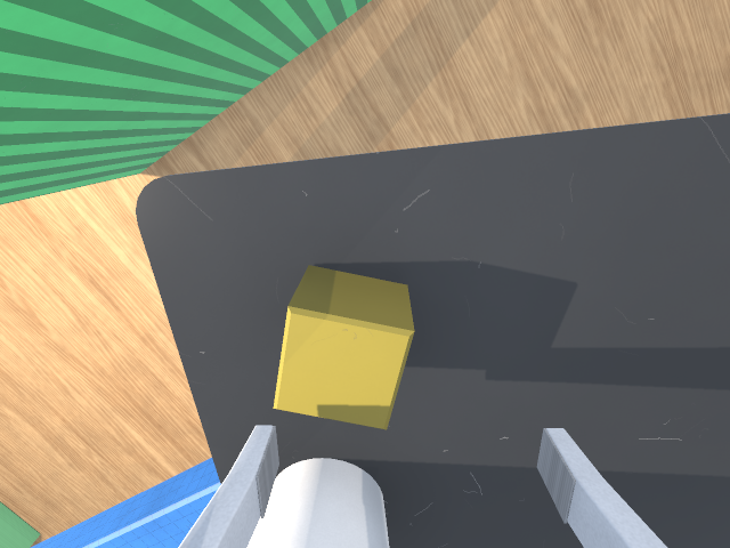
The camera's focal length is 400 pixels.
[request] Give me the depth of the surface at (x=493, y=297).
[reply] It's about 15.3 cm away.
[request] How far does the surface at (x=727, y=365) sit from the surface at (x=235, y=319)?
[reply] Just about 19.9 cm.
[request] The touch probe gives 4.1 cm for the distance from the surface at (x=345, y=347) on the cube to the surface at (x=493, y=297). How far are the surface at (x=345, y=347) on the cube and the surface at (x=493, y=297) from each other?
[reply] That's given as 4.1 cm.
